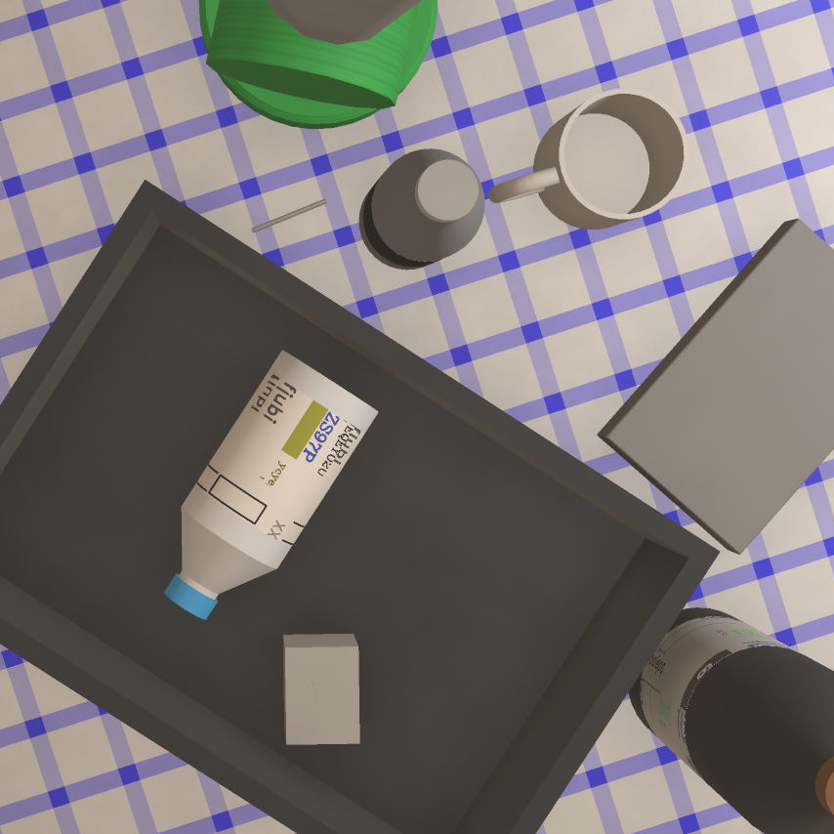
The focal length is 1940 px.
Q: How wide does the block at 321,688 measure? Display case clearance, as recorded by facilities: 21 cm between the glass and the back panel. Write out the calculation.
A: Distance ≈ 114.4 cm
Endpoints: (284, 689), (358, 688)
Span in pixels = √((358 - 284)² + (689 - 688)²) = 74 px
True span = distance × span in pixels / focal length = 114.4 × 74 / 1940 = 4.4 cm
